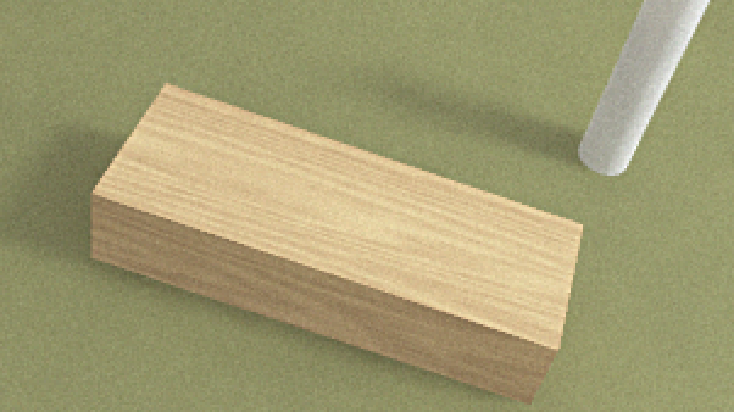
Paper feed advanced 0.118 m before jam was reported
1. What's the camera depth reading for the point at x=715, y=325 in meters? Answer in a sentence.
The point at x=715, y=325 is at a depth of 0.398 m.
